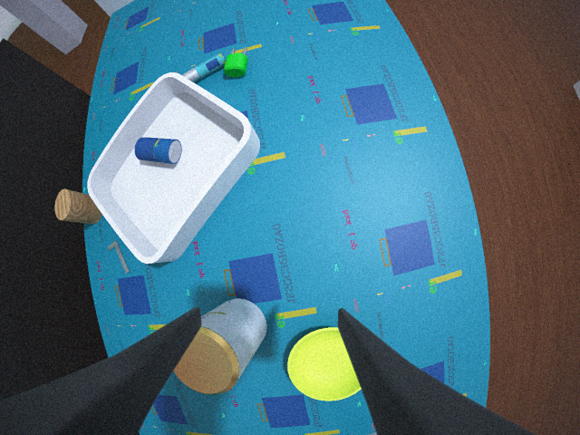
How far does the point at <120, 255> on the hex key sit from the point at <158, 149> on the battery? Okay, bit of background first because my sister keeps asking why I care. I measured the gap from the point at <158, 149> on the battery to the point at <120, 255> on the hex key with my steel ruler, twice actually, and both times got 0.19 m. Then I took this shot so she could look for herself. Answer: 0.19 m
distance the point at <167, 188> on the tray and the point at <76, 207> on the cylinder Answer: Around 0.169 m
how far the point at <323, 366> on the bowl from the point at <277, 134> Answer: Around 0.34 m
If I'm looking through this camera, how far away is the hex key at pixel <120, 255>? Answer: Around 0.373 m
